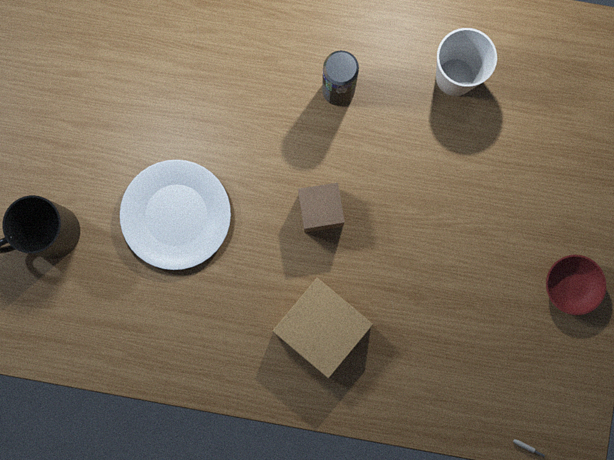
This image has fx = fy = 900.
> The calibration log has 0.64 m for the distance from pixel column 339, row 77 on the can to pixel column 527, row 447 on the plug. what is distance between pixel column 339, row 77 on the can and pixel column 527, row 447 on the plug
Based on your figure, 0.64 m.
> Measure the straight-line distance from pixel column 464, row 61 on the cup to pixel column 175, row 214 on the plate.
0.53 m
